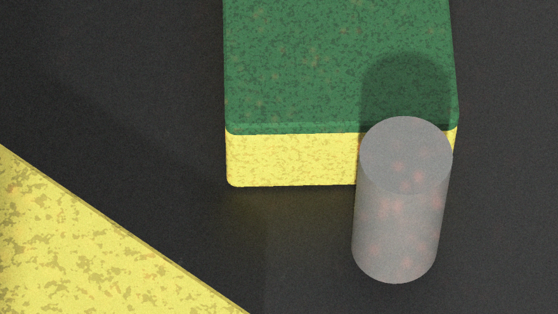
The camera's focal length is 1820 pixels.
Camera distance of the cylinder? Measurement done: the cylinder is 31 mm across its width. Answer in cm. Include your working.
Real size ≈ 3.1 cm, as given
Opposite edges: (356, 192), (444, 207)
Size in the image = √((444 - 356)² + (207 - 192)²) = 89 px
Distance from the camera = focal length × real size / size in the image = 1820 × 3.1 / 89 = 63.4 cm
